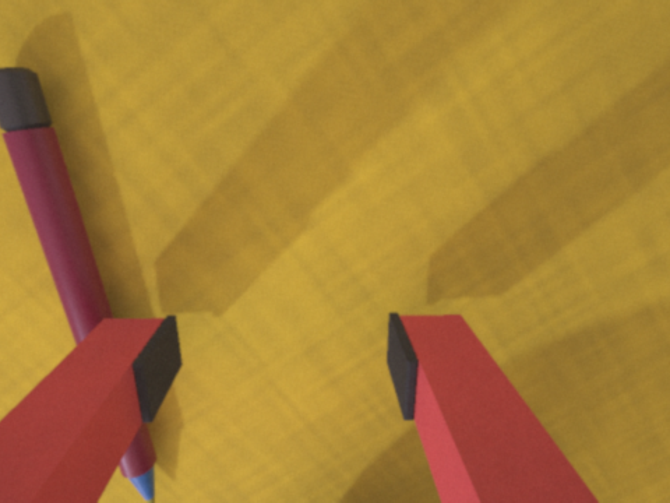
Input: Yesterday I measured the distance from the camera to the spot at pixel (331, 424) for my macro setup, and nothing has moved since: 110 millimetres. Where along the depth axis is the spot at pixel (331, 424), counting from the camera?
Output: 110 millimetres
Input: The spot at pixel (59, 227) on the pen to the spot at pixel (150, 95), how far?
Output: about 32 millimetres
